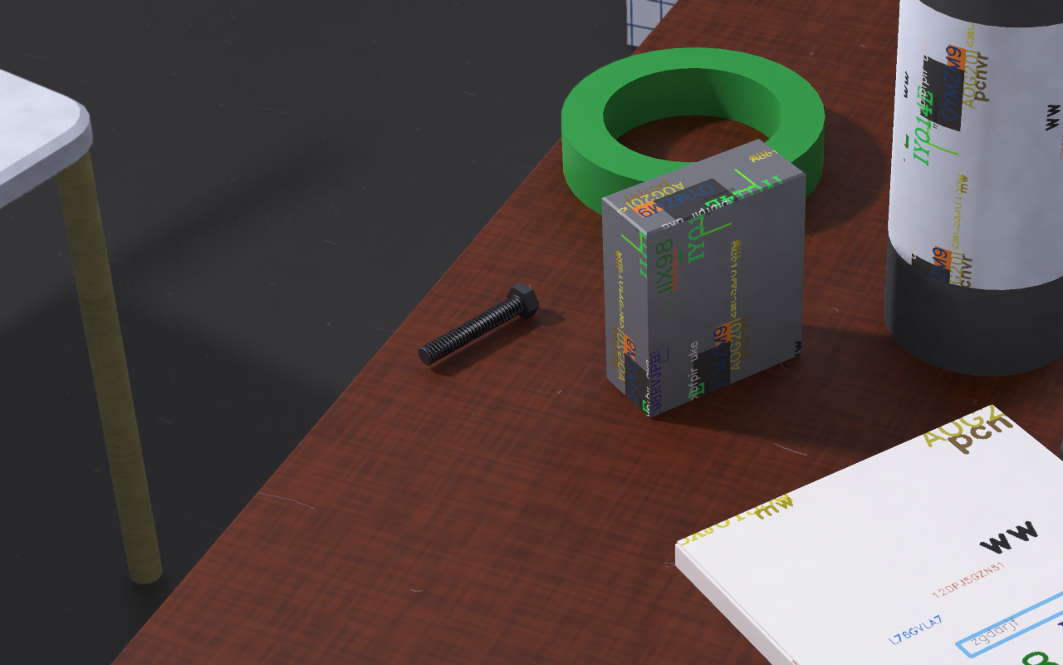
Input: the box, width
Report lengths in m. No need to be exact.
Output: 0.08 meters
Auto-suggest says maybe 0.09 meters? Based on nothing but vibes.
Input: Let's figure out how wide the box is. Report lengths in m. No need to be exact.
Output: 0.08 meters
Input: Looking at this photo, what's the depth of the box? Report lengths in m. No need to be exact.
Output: 0.9 meters
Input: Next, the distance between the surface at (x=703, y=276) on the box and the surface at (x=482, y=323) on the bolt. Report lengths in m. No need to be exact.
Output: 0.1 meters
